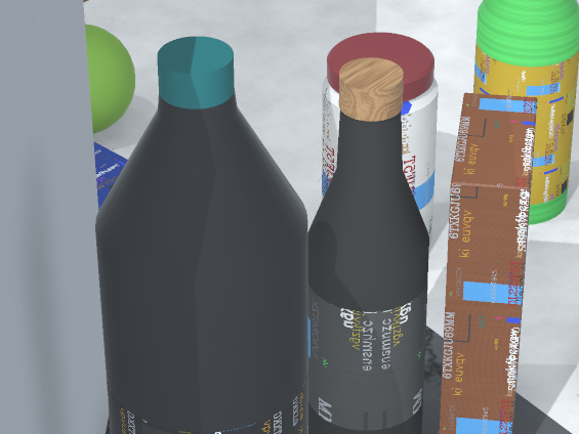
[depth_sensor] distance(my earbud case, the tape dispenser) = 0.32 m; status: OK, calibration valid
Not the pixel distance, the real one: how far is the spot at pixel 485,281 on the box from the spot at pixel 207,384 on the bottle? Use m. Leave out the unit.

0.204

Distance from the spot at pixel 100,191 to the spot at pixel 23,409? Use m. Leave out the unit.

0.401

